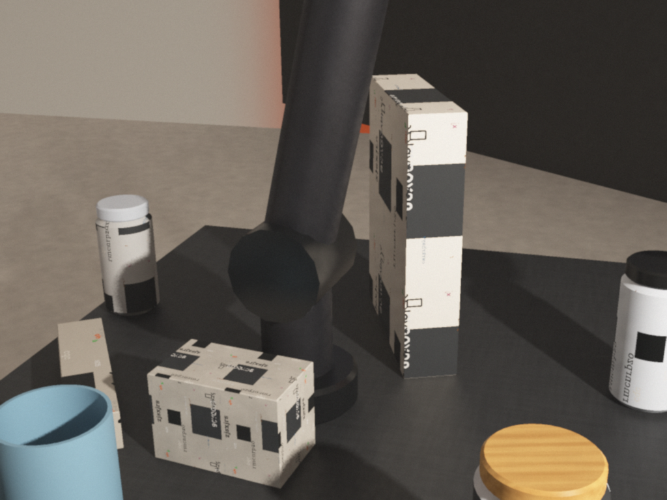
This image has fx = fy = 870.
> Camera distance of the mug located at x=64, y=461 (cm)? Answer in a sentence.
The depth is 58.6 centimeters.
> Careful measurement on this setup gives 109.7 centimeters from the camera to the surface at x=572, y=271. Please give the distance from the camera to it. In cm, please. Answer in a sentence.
It's 109.7 centimeters away.
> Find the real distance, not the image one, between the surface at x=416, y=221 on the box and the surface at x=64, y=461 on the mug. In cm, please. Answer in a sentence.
It comes to 36.7 centimeters.
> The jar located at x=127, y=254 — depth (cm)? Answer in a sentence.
It's 95.9 centimeters away.
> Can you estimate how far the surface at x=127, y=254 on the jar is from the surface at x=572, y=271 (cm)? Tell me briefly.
Straight line: 54.4 centimeters.
